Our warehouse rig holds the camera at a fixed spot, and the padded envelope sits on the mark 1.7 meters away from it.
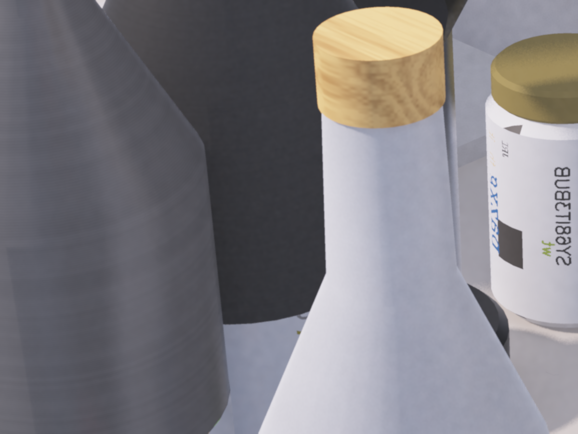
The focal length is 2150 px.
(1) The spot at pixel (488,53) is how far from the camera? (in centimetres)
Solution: 117 centimetres
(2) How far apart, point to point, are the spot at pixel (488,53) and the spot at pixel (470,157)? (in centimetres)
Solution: 10.5 centimetres
